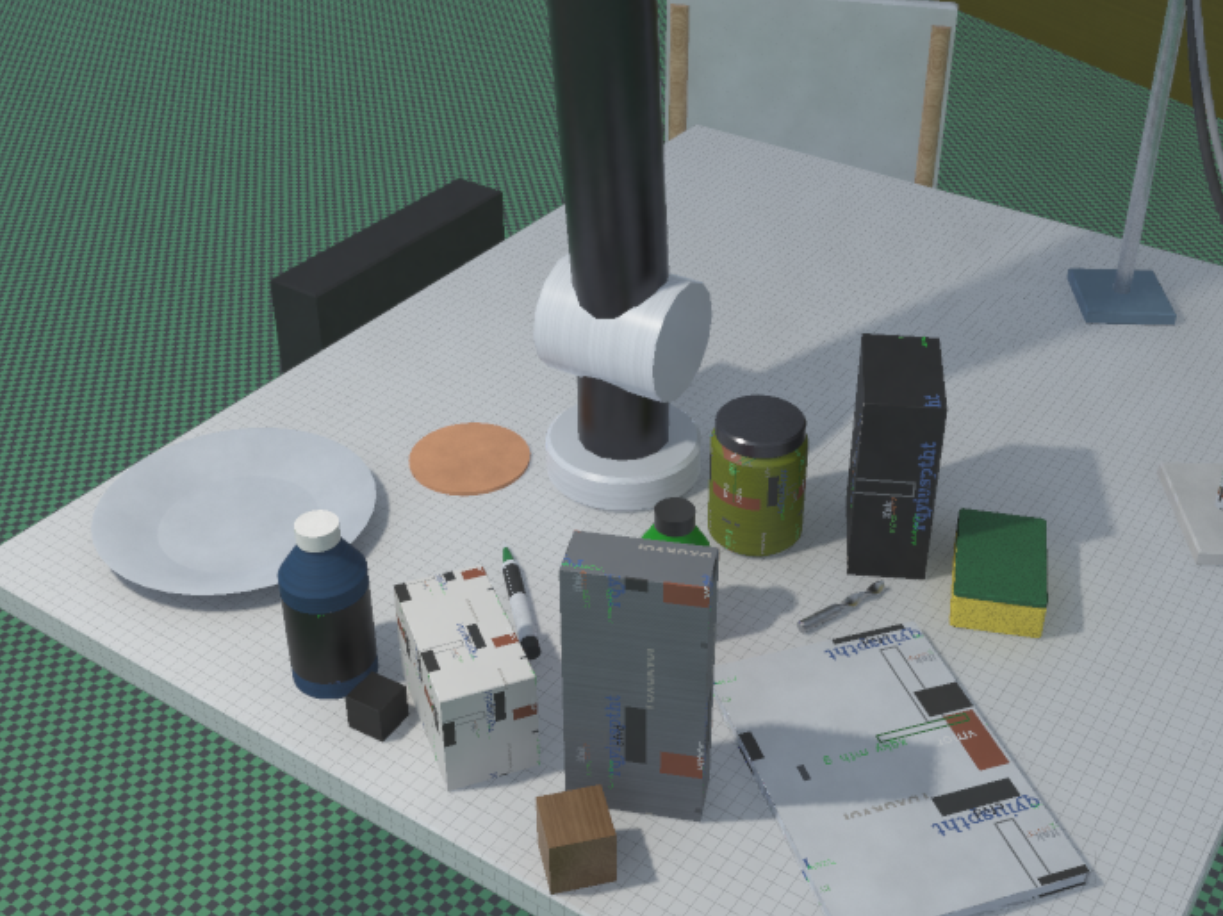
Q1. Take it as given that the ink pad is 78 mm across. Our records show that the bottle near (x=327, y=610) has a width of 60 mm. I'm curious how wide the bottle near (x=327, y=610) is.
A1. 60 mm

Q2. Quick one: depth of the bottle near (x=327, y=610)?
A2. about 1052 mm

